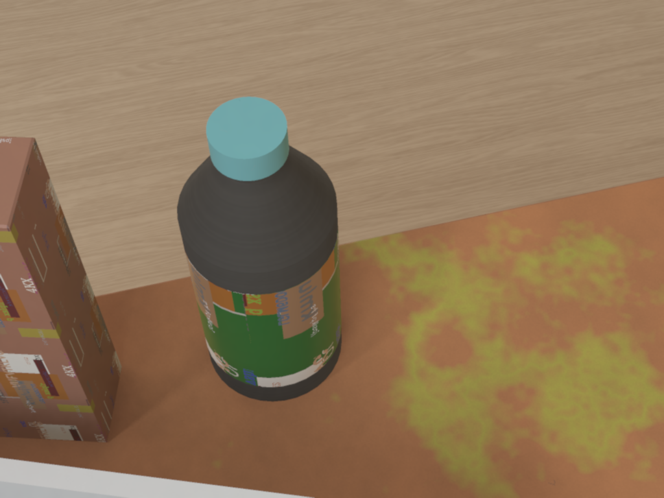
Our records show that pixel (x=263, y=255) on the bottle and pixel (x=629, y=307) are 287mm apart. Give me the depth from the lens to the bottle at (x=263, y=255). around 585mm
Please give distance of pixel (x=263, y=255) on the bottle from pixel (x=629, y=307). 287mm
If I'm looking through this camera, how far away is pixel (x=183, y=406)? around 714mm
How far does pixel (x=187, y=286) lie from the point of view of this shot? around 765mm
